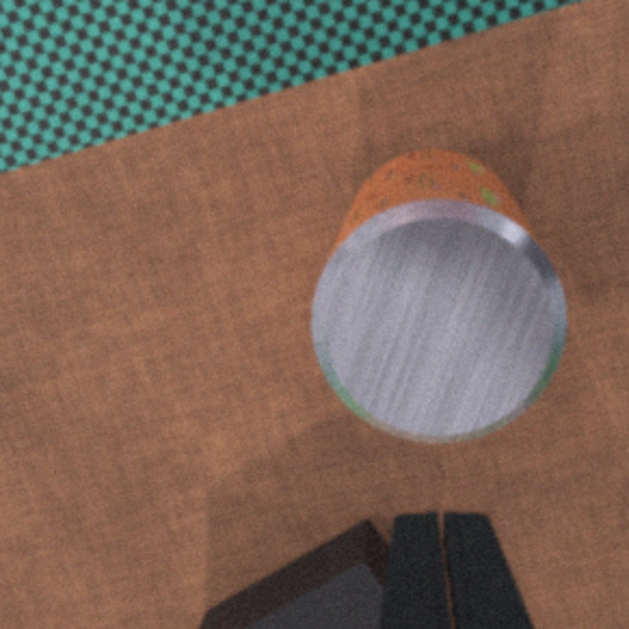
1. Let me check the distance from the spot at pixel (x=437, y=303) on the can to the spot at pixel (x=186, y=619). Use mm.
The straight-line distance between the spot at pixel (x=437, y=303) on the can and the spot at pixel (x=186, y=619) is 241 millimetres.
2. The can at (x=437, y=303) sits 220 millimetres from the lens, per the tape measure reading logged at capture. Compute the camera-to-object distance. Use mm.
The can at (x=437, y=303) sits 220 millimetres from the camera.
